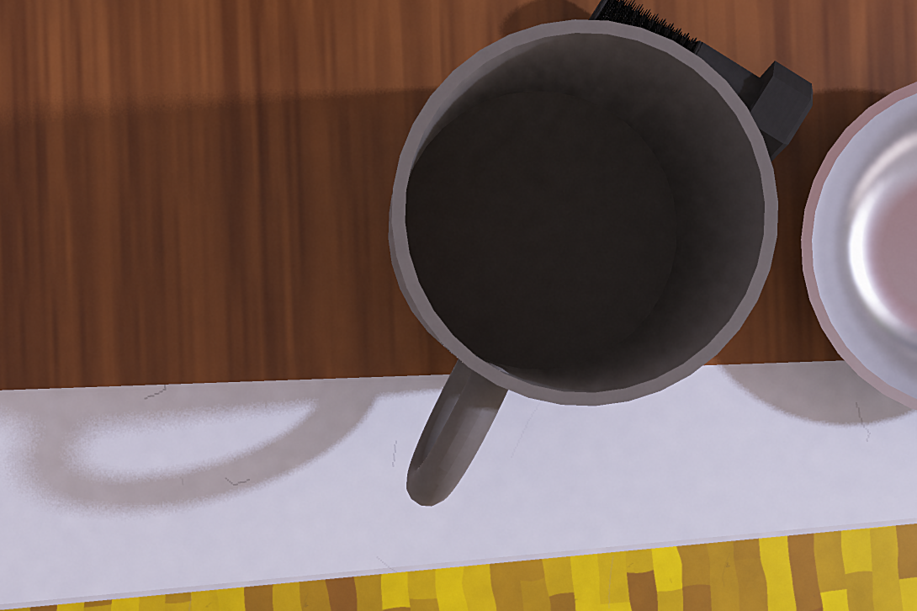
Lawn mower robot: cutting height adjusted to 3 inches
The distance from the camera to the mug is 17 inches.
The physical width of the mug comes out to 3 inches.
